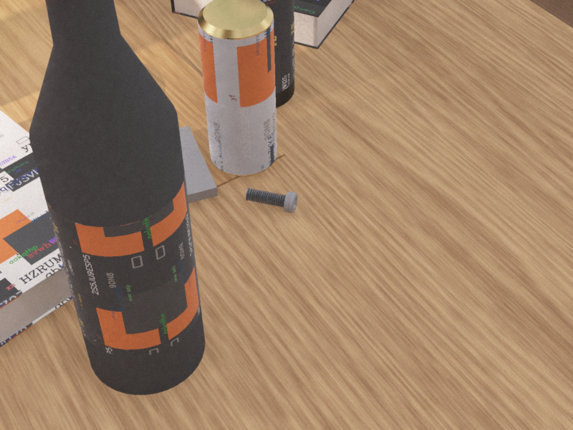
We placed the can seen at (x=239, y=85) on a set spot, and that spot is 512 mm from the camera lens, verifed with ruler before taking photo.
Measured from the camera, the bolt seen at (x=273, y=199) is 540 mm away.
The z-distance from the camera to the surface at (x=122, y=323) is 414 mm.
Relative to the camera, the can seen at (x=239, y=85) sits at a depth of 512 mm.
